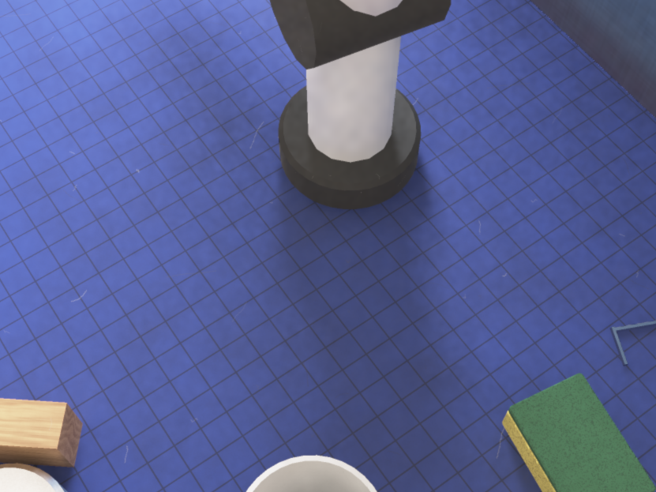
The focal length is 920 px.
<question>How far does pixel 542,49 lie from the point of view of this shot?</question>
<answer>About 792 millimetres.</answer>
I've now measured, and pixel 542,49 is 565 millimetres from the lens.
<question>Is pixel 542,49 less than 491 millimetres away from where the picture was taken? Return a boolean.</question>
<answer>False</answer>
